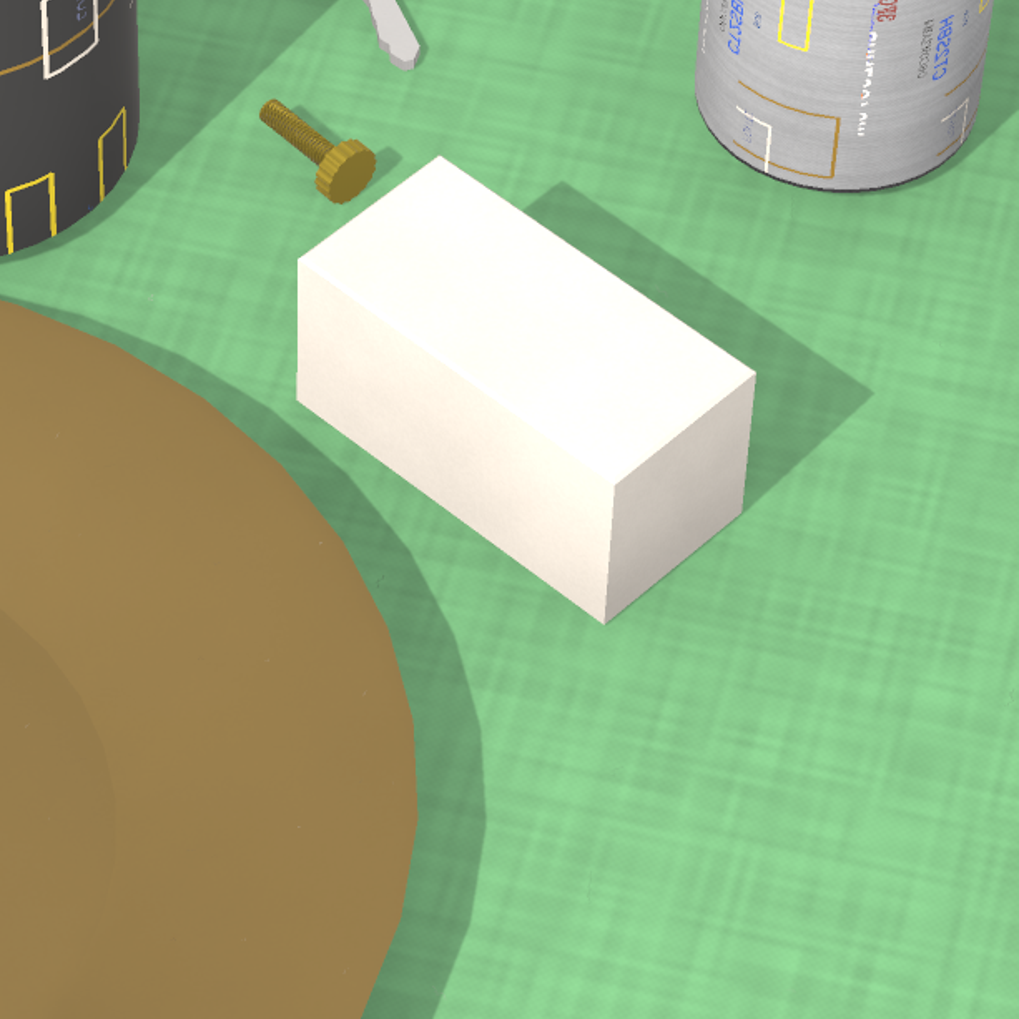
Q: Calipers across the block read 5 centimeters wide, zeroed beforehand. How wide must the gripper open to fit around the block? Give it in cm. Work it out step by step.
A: Actual size = 5.0 cm (as stated)
So the width is 5.0 cm.
